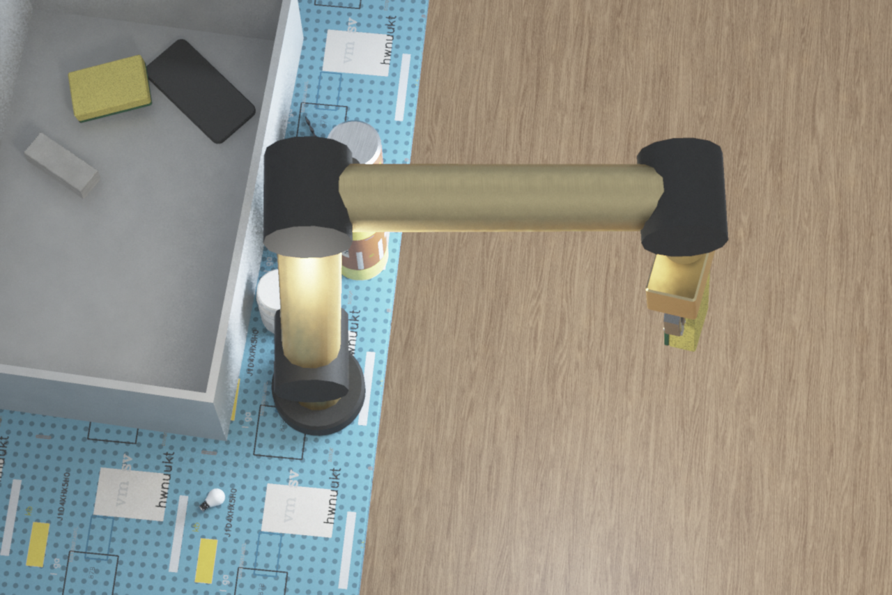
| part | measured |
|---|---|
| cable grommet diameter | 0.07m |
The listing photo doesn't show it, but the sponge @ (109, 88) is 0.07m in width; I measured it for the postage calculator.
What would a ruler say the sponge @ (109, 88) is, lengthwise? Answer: roughly 0.1m
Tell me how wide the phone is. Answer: roughly 0.07m
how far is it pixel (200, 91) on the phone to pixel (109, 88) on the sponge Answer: roughly 0.12m
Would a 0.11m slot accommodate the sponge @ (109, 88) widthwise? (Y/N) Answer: Y
